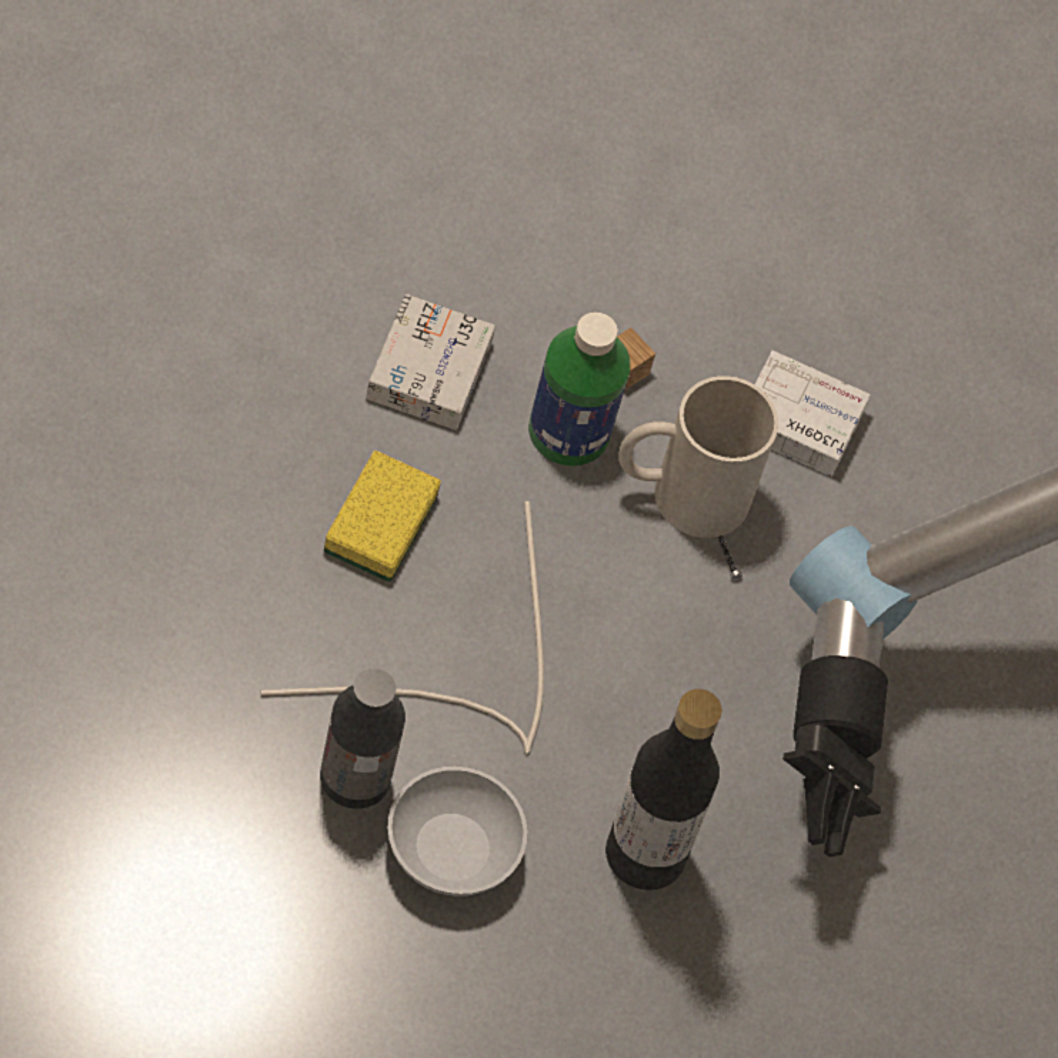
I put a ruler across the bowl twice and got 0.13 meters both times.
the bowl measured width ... 0.13 meters.
